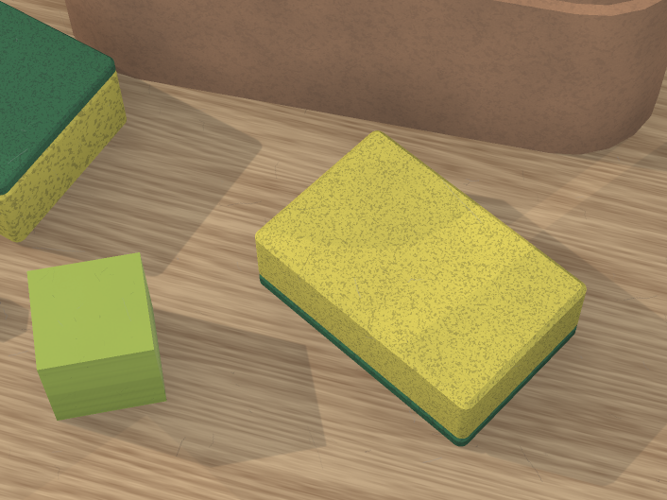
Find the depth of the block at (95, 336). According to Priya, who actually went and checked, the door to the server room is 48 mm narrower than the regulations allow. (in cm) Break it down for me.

Physical size ≈ 4.2 cm
Edge pixels: (34, 347), (155, 327)
Size in pixels = √((155 − 34)² + (347 − 327)²) = 123 px
Focal length ≈ 1480 px
Depth = focal length × physical size / size in pixels = 1480 × 4.2 / 123 = 50.5 cm
